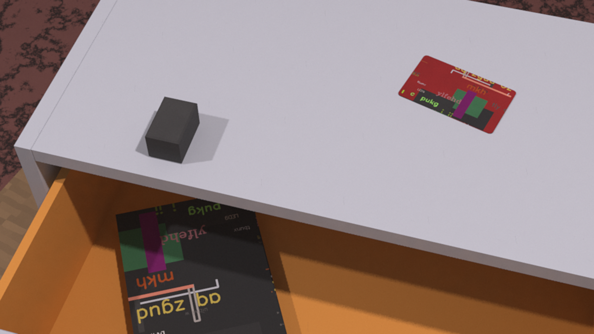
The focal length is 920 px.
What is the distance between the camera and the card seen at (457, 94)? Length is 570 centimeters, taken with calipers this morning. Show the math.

570 centimeters can't be right, so I'll go by the picture.
True span ≈ 8.5 cm
Edge pixels: (411, 73), (504, 113)
Span in the image = √((504 − 411)² + (113 − 73)²) = 101 px
Distance from the camera = focal length × true span ÷ span in the image = 920 × 8.5 ÷ 101 = 77.4 cm
